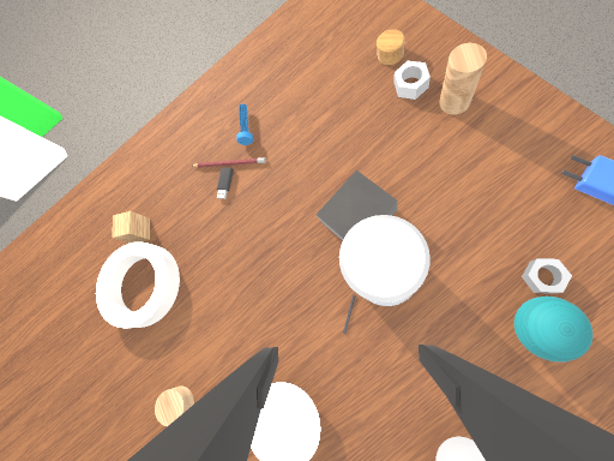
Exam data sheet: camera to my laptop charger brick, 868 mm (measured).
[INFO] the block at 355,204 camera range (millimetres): 360
